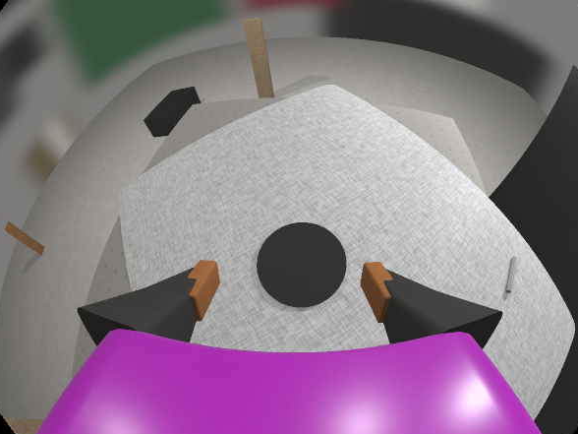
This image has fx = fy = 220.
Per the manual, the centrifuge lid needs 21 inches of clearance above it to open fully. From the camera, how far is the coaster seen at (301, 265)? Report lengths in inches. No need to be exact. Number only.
8
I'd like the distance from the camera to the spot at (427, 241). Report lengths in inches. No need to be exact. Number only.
8
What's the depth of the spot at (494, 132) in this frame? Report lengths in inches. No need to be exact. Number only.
60
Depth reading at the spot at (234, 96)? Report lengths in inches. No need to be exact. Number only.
82
